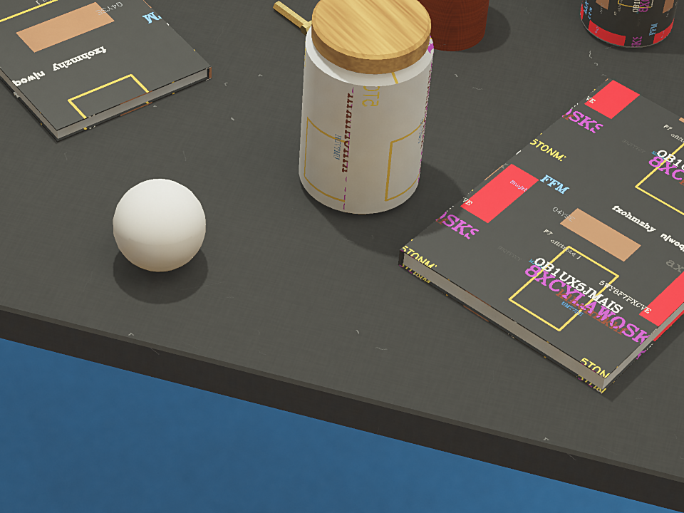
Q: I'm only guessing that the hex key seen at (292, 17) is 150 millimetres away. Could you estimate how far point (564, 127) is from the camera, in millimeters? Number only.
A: 1284
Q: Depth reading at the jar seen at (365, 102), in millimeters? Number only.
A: 1162
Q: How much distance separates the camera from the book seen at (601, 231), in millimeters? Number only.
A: 1216
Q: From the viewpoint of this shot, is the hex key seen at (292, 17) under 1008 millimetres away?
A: No.
